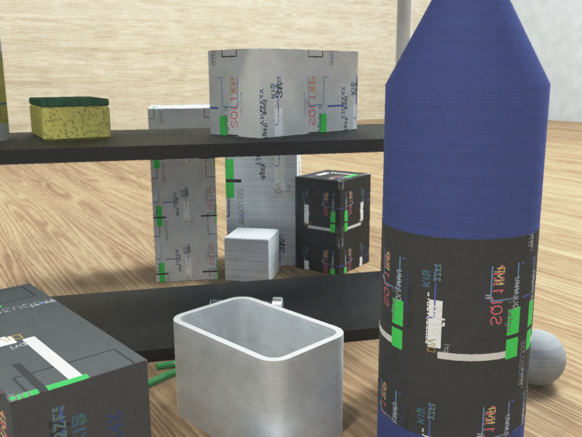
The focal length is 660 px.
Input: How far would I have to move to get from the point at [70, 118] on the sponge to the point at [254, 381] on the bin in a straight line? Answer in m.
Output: About 0.297 m
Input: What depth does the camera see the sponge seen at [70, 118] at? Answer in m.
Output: About 0.565 m
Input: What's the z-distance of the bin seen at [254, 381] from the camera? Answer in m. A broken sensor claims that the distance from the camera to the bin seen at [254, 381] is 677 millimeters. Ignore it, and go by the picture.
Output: About 0.404 m
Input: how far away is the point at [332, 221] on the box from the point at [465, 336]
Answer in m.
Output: About 0.444 m
